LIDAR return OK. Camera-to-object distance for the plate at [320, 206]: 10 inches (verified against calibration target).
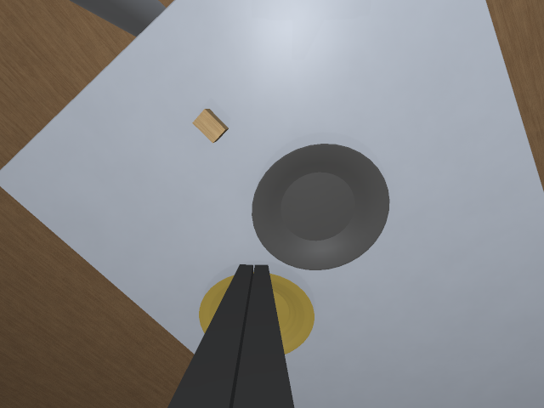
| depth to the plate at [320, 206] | 10 inches |
